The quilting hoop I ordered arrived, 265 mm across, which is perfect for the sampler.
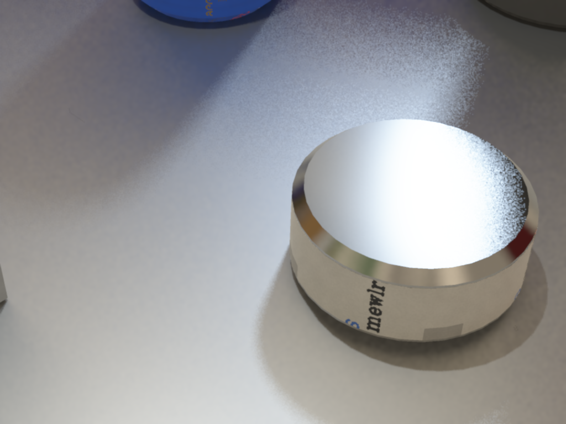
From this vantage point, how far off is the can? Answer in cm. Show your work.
Real span ≈ 8.2 cm
Endpoints: (290, 223), (534, 237)
Apparent span = √((534 - 290)² + (237 - 223)²) = 244 px
Focal length ≈ 1070 px
Depth = focal length × real span / apparent span = 1070 × 8.2 / 244 = 36.0 cm
